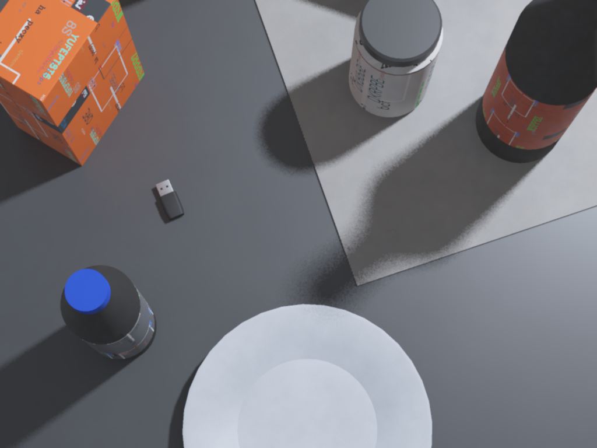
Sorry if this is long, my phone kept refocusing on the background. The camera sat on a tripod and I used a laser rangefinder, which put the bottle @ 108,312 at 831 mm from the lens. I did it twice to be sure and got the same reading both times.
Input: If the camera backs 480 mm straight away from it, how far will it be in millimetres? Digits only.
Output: 1311
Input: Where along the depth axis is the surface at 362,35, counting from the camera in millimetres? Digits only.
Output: 899
